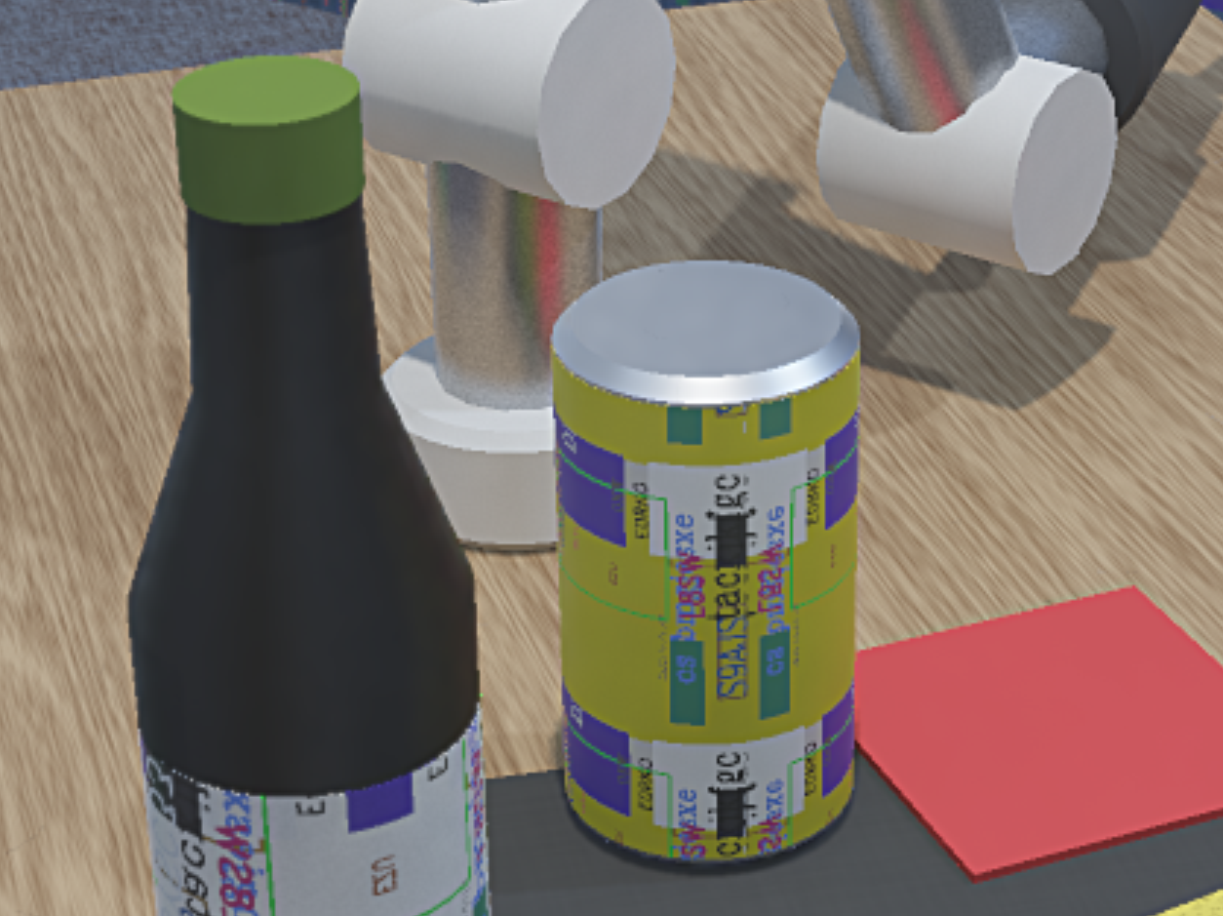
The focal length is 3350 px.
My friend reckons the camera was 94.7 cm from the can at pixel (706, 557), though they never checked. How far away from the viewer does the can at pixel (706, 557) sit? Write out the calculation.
Real span: about 13.3 cm
Edge pixels: (705, 261), (705, 864)
Span in the image = 864 - 261 = 603 px
Depth = focal length * real span / span in the image = 3350 * 13.3 / 603 = 73.9 cm
